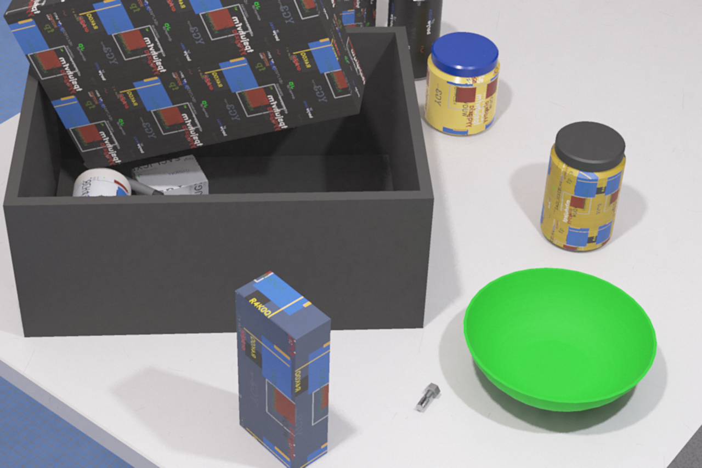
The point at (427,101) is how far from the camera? 1.72 meters.
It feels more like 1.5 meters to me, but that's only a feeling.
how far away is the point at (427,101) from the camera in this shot It's about 1.72 meters away.
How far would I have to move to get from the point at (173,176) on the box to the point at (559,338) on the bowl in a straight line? Around 0.46 meters, point to point.
